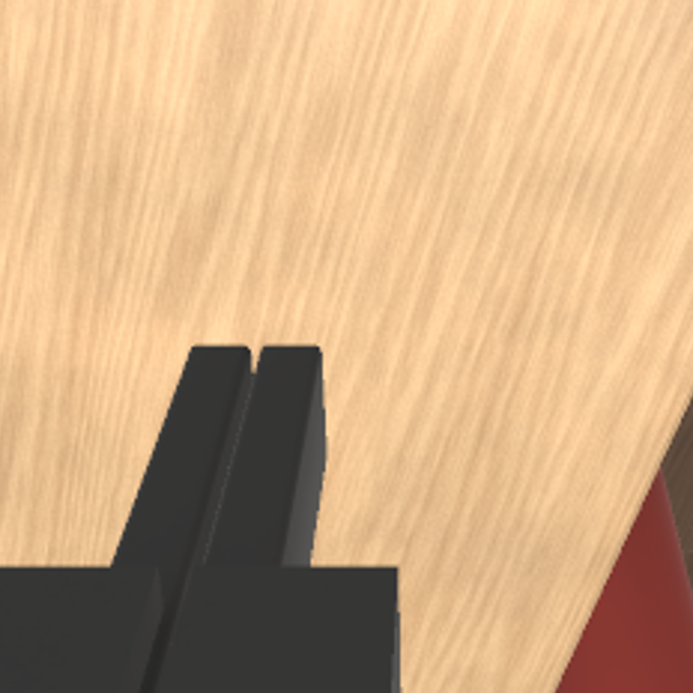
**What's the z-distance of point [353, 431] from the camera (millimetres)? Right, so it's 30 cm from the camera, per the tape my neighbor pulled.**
300

